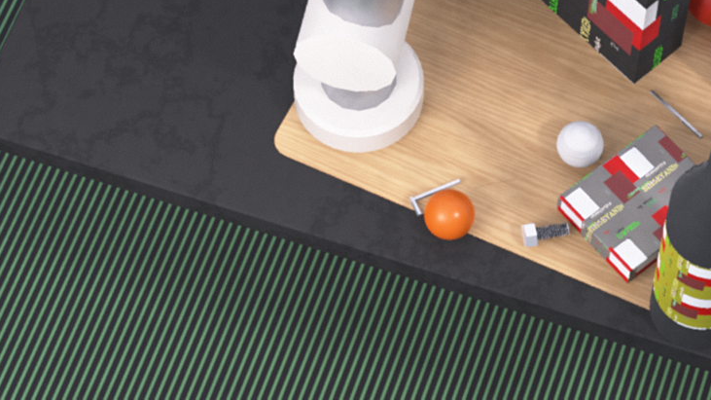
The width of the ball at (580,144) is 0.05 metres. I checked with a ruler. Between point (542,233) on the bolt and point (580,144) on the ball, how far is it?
0.11 metres
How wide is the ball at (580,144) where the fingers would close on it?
0.05 metres
